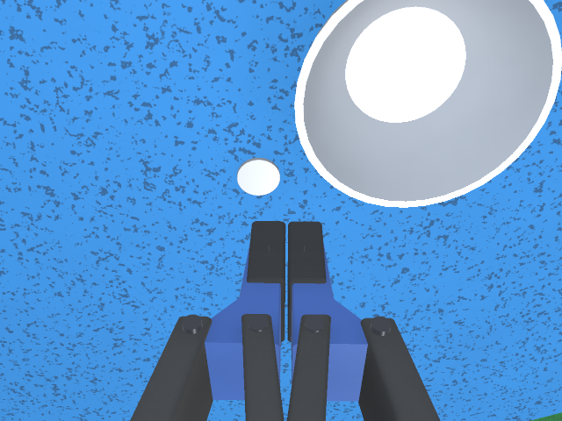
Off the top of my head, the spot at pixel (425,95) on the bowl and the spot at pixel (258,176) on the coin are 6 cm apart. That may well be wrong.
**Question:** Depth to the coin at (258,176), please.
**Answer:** It's about 23.4 cm away.

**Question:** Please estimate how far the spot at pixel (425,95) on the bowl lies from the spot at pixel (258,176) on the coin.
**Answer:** Straight line: 8 cm.

